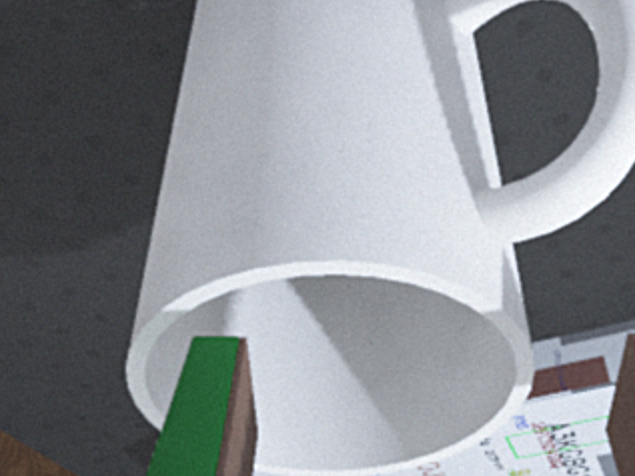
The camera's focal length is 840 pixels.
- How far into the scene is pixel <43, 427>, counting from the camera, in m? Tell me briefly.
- About 0.383 m.
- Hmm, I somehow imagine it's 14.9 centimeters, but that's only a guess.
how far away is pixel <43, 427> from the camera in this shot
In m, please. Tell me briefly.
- Somewhere near 0.383 m.
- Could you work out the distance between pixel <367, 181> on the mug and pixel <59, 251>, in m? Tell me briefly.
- It's about 0.184 m.
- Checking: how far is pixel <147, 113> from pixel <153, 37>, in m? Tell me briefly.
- I'd say 0.027 m.
